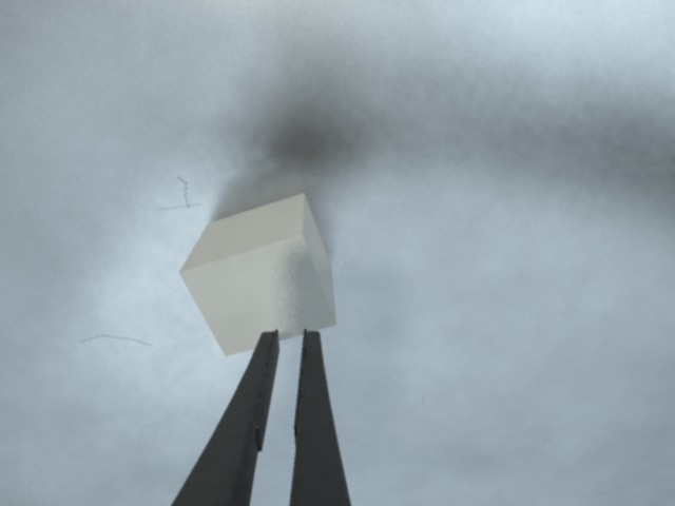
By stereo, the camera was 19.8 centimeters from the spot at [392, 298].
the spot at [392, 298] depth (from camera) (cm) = 19.8
